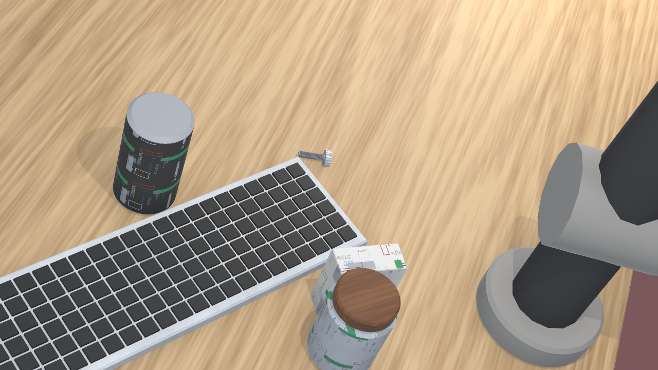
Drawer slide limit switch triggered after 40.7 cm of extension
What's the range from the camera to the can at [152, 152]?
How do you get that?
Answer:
True size ≈ 6.4 cm
Opposite edges: (120, 147), (185, 160)
Apparent size = sqrt((185 - 120)^2 + (160 - 147)^2) = 66 px
Focal length ≈ 1080 px
Distance = focal length * true size / apparent size = 1080 * 6.4 / 66 = 104.7 cm
